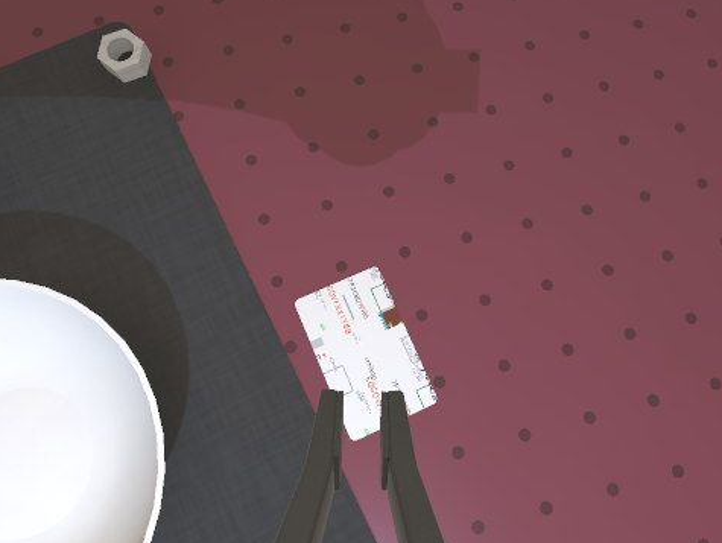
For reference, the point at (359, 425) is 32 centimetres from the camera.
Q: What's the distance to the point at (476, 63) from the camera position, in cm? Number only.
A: 37.1
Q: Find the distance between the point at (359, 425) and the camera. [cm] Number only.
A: 32
